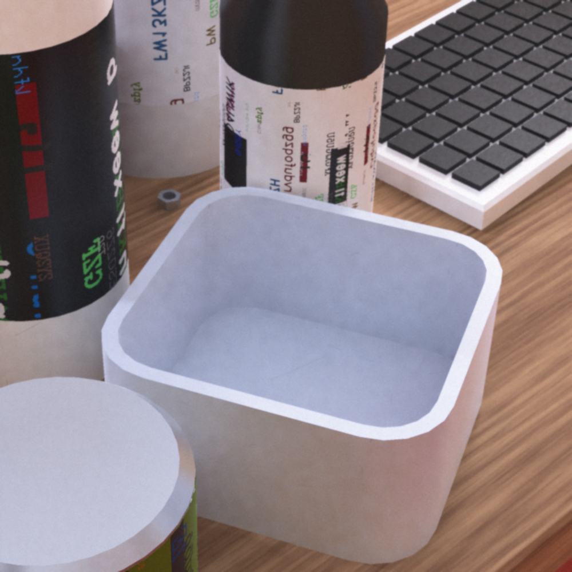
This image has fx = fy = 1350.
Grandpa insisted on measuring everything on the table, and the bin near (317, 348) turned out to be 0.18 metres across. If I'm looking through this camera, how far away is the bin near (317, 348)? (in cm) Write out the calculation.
Physical size ≈ 18.0 cm (from the question)
Endpoints: (112, 310), (475, 418)
Apparent size = √((475 - 112)² + (418 - 310)²) = 379 px
Distance from the camera = focal length × physical size / apparent size = 1350 × 18.0 / 379 = 64.1 cm
